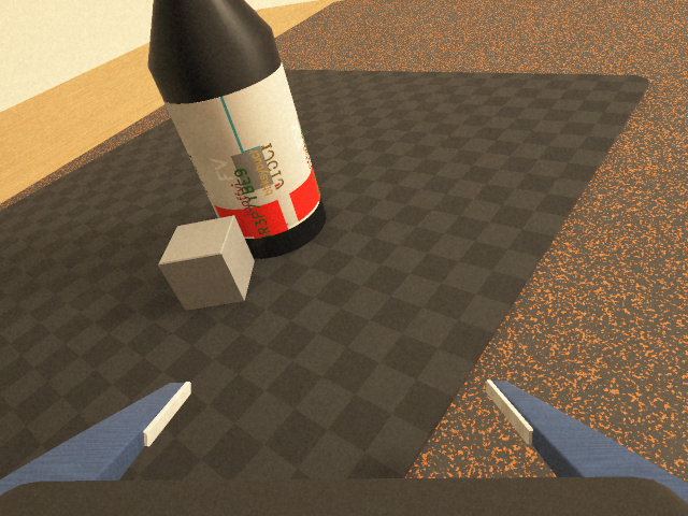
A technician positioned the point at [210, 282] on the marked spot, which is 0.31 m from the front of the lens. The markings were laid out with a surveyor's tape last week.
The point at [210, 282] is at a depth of 0.31 m.
